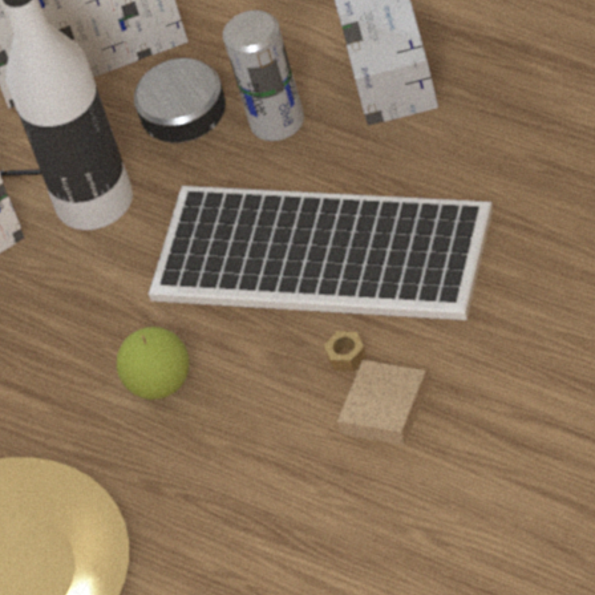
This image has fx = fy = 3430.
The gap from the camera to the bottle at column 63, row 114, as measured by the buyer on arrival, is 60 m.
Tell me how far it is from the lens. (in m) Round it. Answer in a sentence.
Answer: That 60 m doesn't fit this picture. I'd estimate 3.1 m.
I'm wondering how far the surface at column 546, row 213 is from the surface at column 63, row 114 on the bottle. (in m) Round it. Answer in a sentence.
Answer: It comes to 0.5 m.
